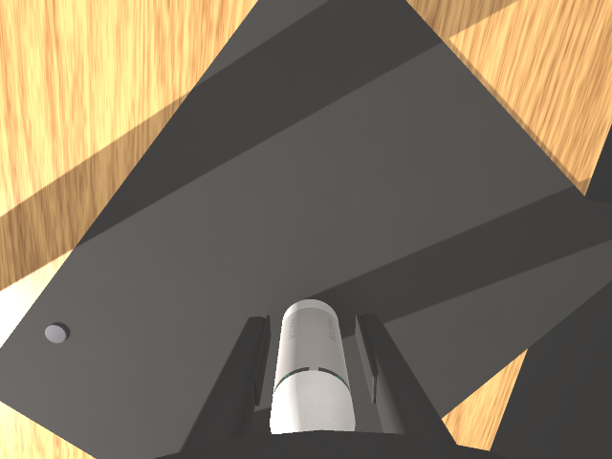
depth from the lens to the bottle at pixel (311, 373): 8.1 in
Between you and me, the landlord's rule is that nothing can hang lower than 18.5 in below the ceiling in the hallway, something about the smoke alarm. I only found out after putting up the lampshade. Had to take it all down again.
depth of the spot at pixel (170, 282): 11.5 in
